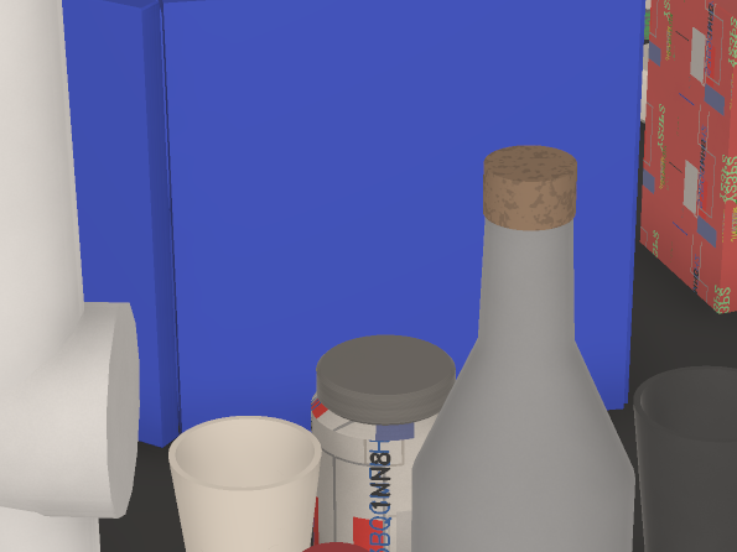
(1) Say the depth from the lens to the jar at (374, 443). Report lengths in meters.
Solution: 1.136 m.
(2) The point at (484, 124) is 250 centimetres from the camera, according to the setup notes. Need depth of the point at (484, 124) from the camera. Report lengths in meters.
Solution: 2.5 m.
